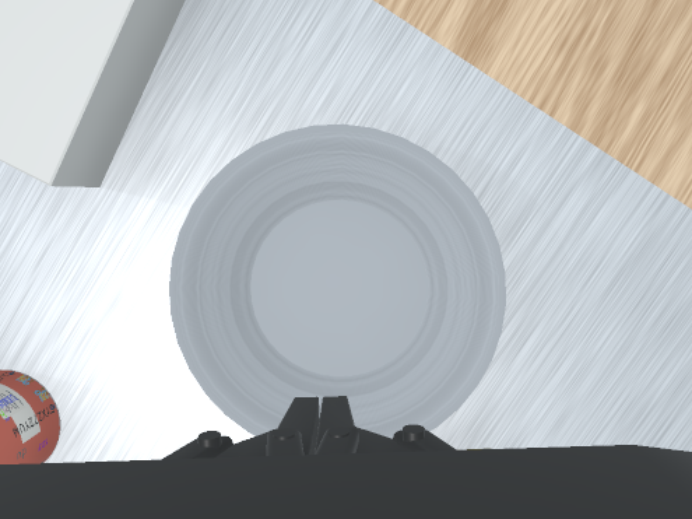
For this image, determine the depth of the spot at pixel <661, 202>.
It's roughly 27.7 centimetres from the lens.
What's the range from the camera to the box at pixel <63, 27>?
24 centimetres from the camera.
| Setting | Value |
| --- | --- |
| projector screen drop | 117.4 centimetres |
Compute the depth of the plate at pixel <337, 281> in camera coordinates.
Roughly 28.6 centimetres.
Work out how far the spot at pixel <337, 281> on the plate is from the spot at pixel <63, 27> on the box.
The distance is about 15.4 centimetres.
